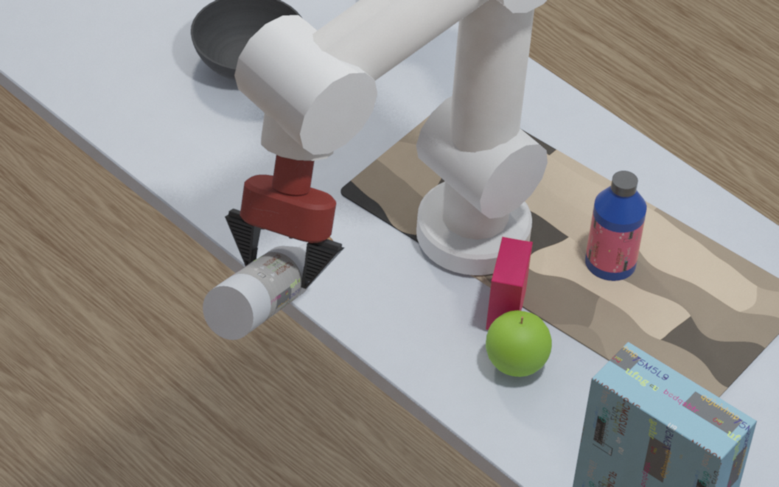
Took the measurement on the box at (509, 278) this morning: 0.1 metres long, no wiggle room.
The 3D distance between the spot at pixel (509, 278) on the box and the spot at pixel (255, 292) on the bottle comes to 0.37 metres.
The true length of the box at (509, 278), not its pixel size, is 0.1 metres.
